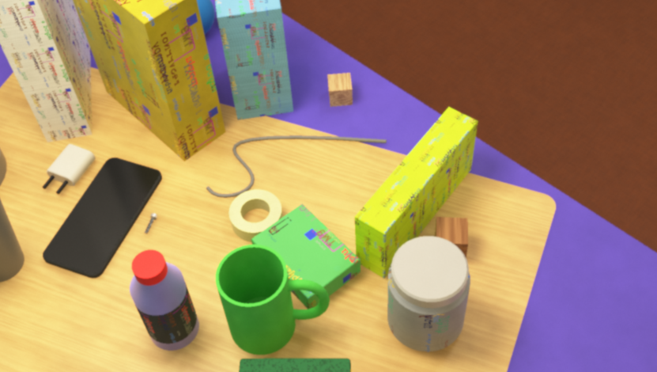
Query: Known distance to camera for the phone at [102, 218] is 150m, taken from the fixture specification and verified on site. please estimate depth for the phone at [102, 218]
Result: I think there's been a mix-up: it looks like 0.936m, not 150m.
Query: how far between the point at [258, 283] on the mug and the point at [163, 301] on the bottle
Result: 0.11m
